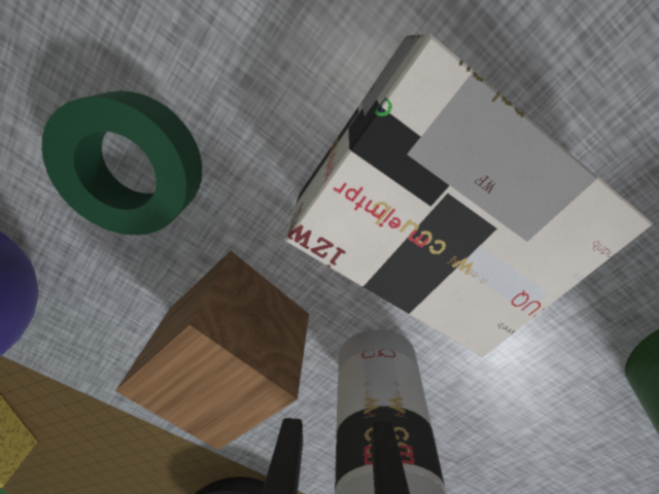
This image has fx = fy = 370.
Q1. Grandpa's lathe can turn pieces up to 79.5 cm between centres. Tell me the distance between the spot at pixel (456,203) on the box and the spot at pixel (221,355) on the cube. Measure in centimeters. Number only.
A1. 10.3

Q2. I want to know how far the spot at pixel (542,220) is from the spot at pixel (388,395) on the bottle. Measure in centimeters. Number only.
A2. 9.9

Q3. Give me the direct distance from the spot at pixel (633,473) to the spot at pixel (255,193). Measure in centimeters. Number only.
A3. 32.7

